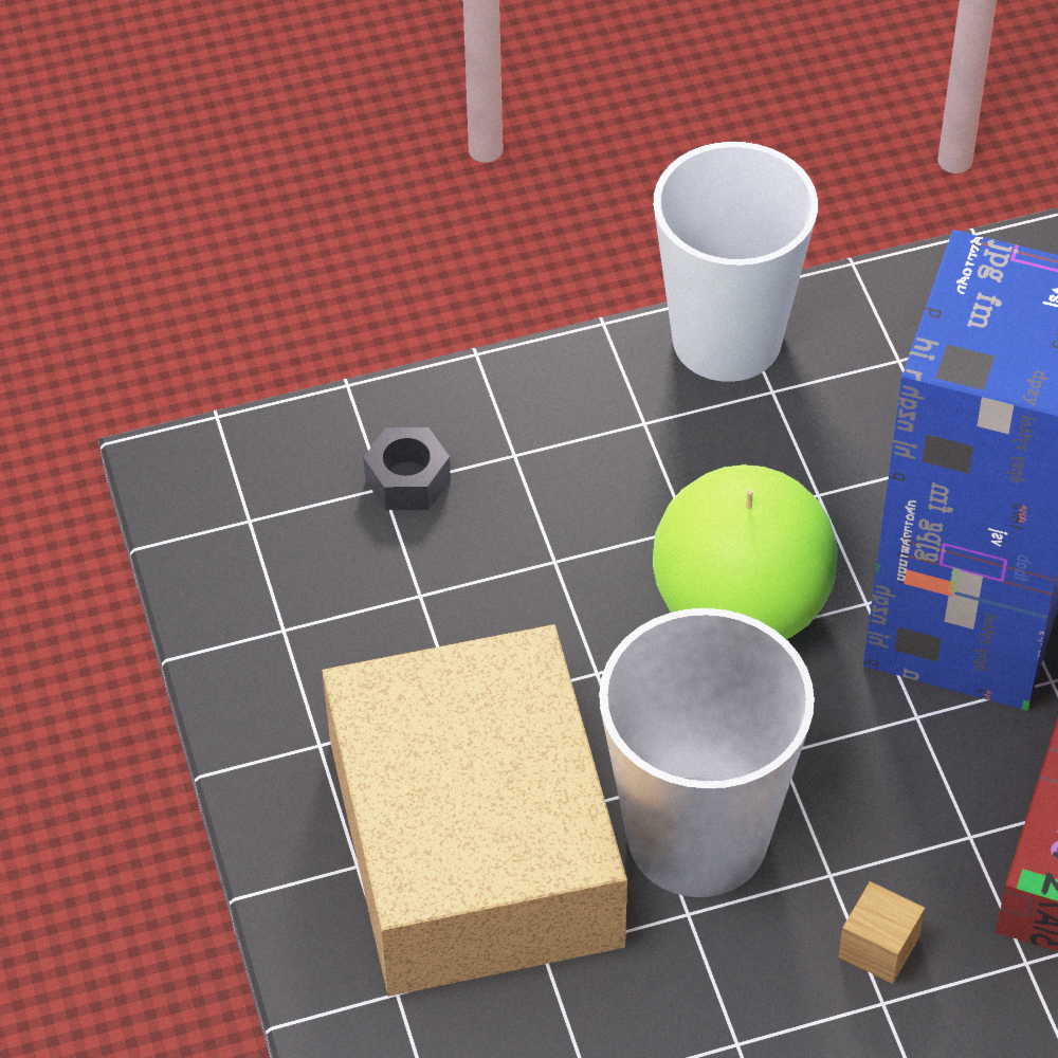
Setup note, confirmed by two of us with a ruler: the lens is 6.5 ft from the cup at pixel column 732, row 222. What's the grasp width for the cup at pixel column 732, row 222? 0.3 ft
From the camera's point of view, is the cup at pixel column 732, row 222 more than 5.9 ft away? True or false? true
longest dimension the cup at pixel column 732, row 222 0.5 ft
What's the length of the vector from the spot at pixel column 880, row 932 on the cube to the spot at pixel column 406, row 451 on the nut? 1.4 ft
